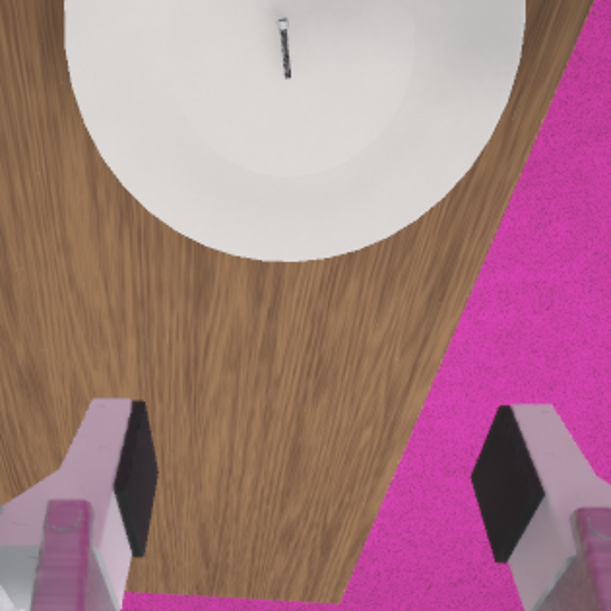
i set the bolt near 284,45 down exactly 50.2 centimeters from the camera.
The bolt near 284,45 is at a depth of 50.2 centimeters.
